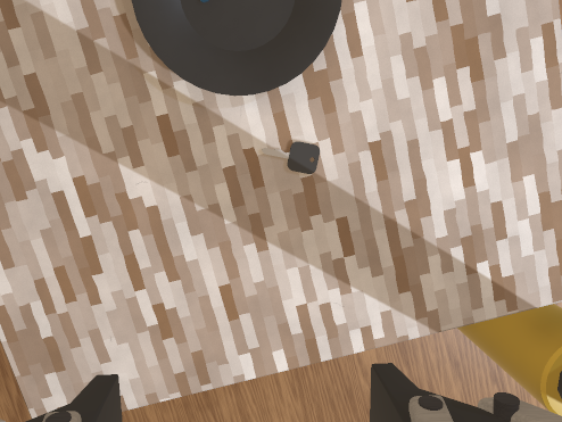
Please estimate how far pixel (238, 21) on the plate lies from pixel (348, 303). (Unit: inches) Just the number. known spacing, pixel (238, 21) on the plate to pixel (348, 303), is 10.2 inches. 10.2
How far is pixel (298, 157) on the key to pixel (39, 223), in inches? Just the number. 9.1
